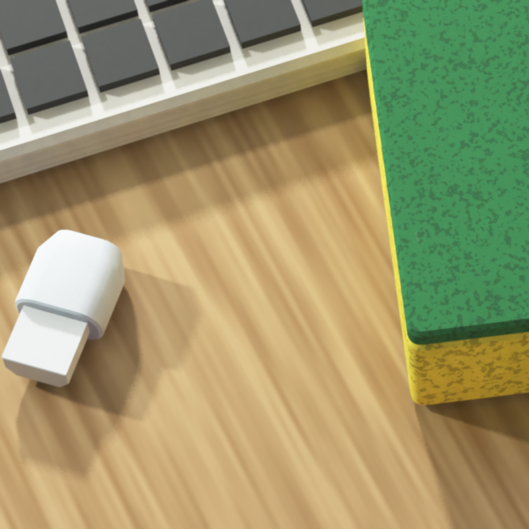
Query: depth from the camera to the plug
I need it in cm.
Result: 68 cm
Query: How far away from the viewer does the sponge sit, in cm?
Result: 66.2 cm
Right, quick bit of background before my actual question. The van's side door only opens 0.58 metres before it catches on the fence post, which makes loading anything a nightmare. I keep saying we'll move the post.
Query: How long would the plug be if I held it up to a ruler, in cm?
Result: 3.9 cm
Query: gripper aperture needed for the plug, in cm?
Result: 2.3 cm
